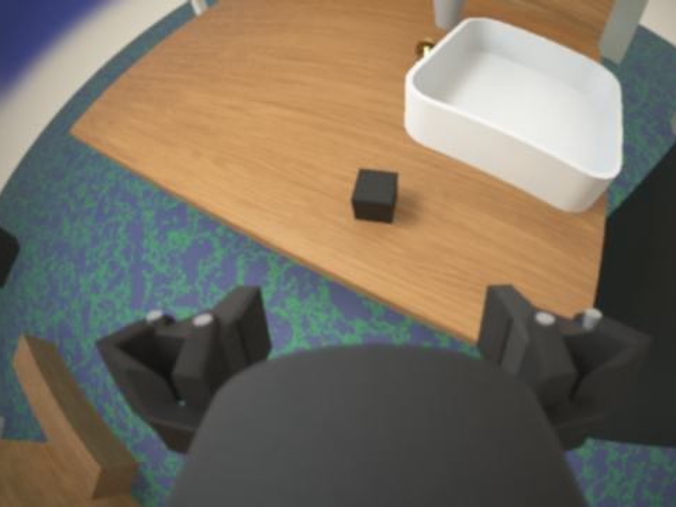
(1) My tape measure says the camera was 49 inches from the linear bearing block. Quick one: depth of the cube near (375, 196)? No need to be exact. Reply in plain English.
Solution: In camera coordinates, the cube near (375, 196) has a depth of 12 inches.
